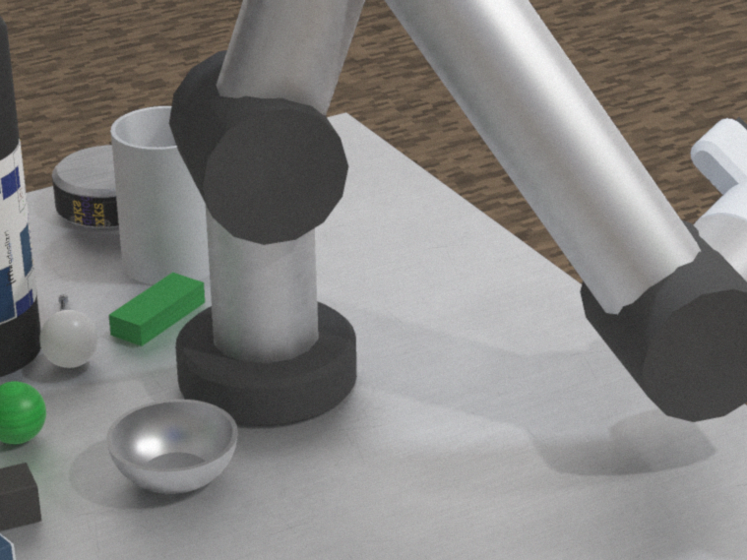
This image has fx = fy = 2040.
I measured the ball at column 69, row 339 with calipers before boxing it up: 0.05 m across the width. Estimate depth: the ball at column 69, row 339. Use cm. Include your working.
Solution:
Physical size = 5.0 cm (from the question)
Endpoints: (44, 351), (94, 326)
Size in pixels = sqrt((94 - 44)**2 + (351 - 326)**2) = 56 px
Depth = focal length * physical size / size in pixels = 2040 * 5.0 / 56 = 182.1 cm
